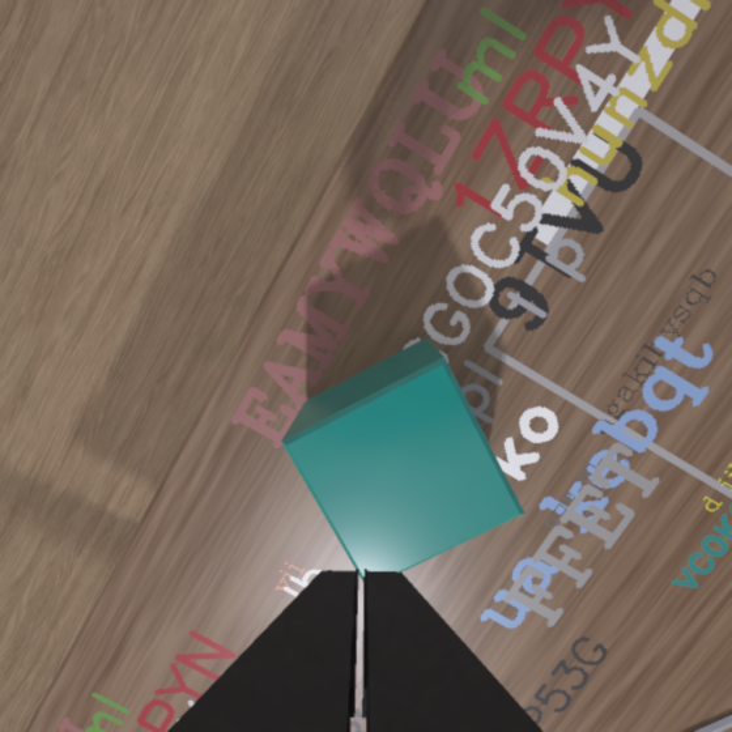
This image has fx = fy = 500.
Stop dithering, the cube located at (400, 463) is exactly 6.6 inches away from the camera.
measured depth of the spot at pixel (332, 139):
41.9 inches
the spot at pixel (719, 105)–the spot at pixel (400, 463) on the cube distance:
7.7 inches
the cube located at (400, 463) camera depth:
6.6 inches
